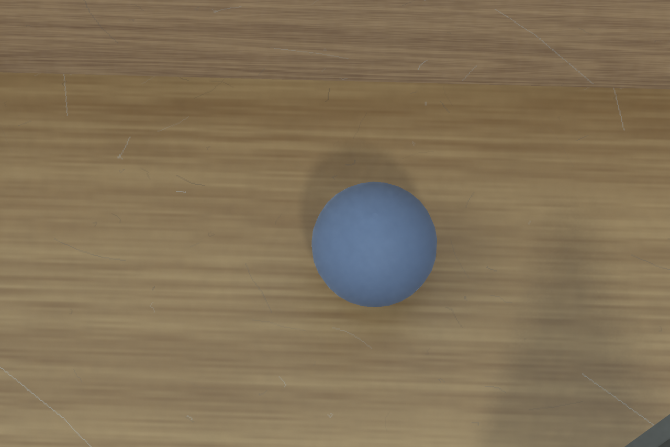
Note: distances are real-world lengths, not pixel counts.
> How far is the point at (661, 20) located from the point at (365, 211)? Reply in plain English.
Roughly 19.6 centimeters in a straight line.
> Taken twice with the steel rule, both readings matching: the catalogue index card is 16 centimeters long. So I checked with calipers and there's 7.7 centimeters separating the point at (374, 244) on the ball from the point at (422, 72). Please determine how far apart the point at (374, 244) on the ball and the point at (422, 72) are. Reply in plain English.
Straight line: 7.7 centimeters.
